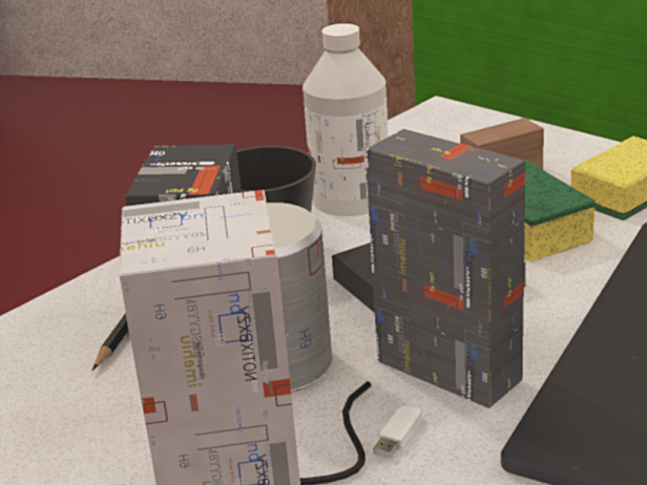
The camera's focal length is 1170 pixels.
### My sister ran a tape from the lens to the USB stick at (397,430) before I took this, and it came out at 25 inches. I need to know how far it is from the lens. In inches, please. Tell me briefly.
The camera is 25 inches from the USB stick at (397,430).

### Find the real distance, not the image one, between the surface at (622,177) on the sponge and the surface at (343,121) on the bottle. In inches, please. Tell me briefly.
I get 8 inches.

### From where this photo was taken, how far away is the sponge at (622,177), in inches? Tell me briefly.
The depth is 33 inches.

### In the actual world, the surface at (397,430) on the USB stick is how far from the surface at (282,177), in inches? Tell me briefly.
10 inches

